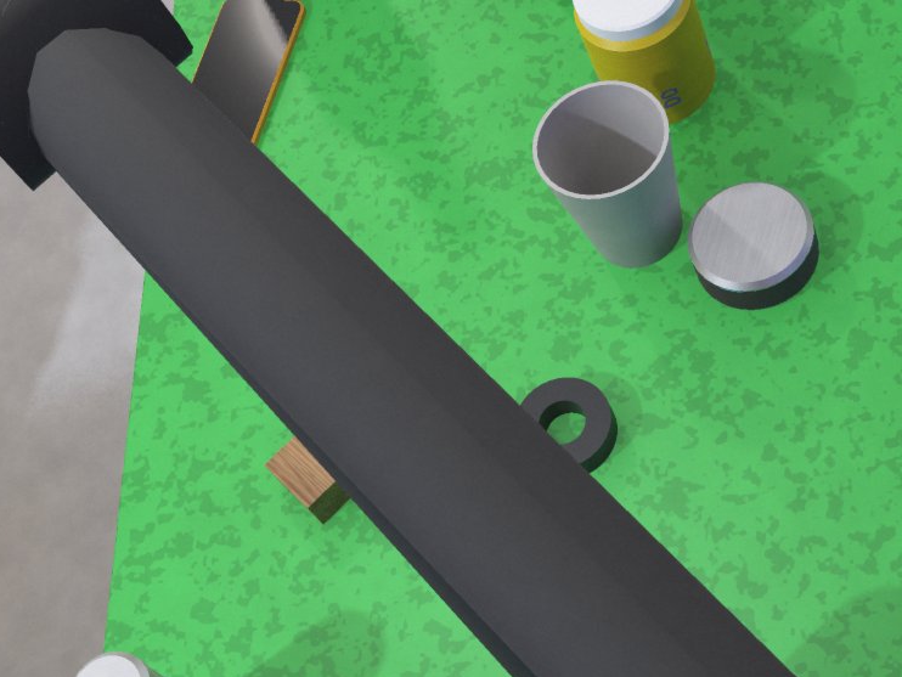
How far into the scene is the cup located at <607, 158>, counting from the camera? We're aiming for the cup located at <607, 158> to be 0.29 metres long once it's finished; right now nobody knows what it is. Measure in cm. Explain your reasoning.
True span ≈ 12.9 cm
Endpoints: (592, 82), (619, 265)
Span in the image = sqrt((619 - 592)^2 + (265 - 82)^2) = 185 px
Focal length ≈ 1890 px
Depth = focal length * true span / span in the image = 1890 * 12.9 / 185 = 131.8 cm
